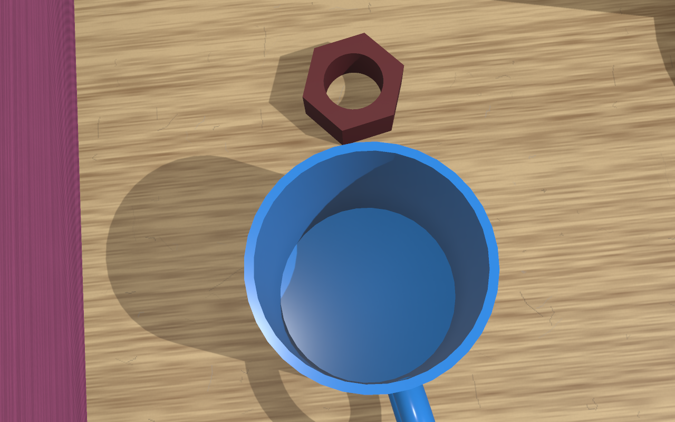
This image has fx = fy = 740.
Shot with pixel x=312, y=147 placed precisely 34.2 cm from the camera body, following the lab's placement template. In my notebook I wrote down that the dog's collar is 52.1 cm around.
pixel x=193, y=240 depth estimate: 33.4 cm.
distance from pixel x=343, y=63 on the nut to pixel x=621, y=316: 16.6 cm.
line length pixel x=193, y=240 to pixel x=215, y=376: 6.1 cm.
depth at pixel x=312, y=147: 34.2 cm.
